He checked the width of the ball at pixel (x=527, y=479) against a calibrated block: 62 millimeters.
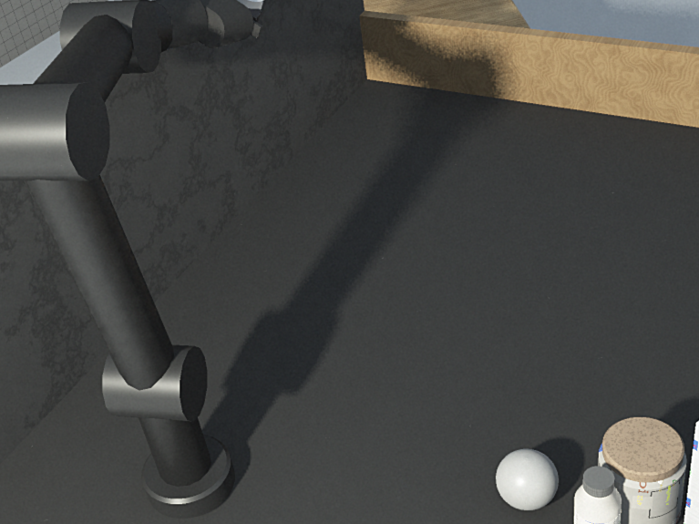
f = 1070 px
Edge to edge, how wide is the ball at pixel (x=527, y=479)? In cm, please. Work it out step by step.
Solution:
Real size = 6.2 cm, as given
No estimate is needed, so the answer is 6.2 cm.
